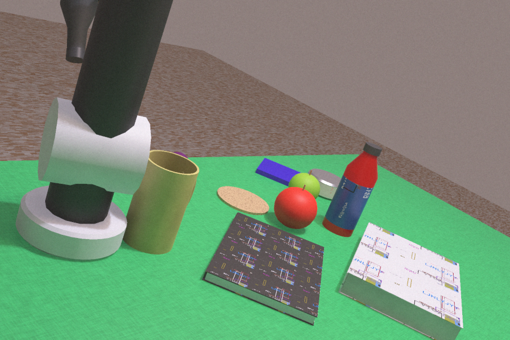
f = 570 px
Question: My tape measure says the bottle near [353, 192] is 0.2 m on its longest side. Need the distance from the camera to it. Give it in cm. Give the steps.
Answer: Real span ≈ 20.0 cm (your figure)
Edge pixels: (334, 233), (374, 144)
Span in pixels = √((374 - 334)² + (233 - 144)²) = 98 px
Depth = focal length · real span / span in pixels = 570 · 20.0 / 98 = 116.3 cm
